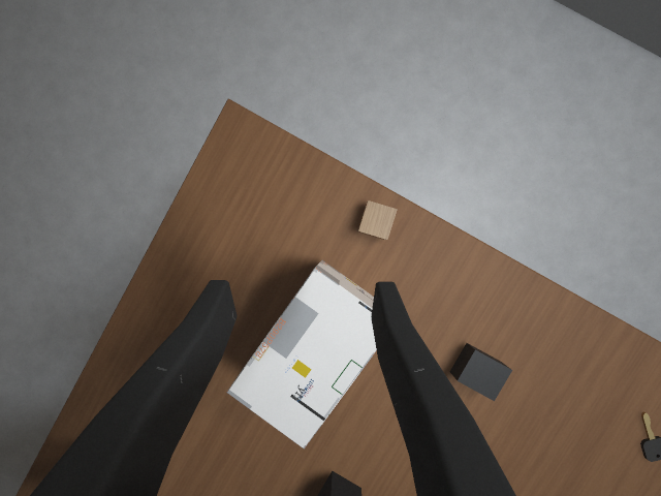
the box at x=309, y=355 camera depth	24 cm
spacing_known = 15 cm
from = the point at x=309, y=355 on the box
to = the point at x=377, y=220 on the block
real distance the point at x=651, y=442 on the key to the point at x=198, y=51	148 cm
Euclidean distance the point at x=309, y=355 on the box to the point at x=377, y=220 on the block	15 cm
